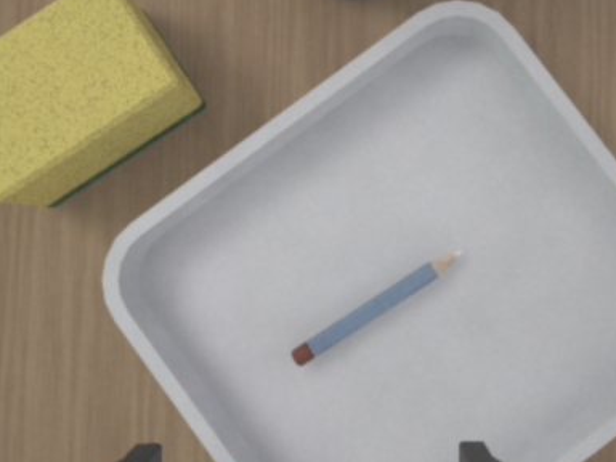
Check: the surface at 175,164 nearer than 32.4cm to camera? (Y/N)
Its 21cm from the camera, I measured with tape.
Y.
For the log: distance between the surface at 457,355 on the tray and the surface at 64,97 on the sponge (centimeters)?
15.2cm.
